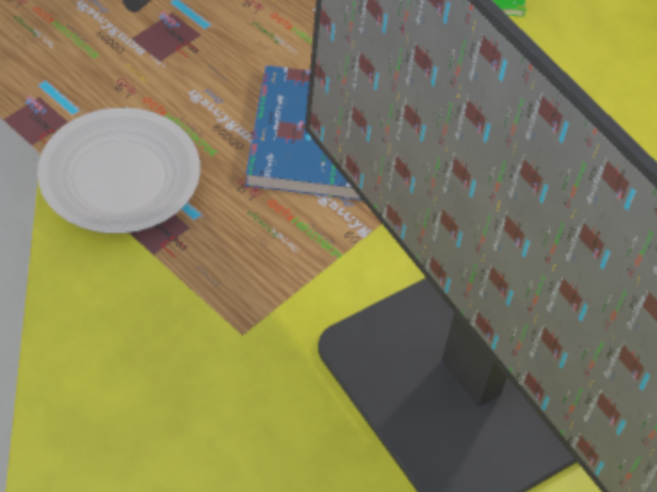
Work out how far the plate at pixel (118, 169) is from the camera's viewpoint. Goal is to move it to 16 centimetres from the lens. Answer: Approx. 129.5 centimetres
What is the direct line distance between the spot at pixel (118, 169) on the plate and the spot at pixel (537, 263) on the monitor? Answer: Approx. 50.7 centimetres
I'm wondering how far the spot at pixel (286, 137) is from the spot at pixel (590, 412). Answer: Approx. 47.4 centimetres
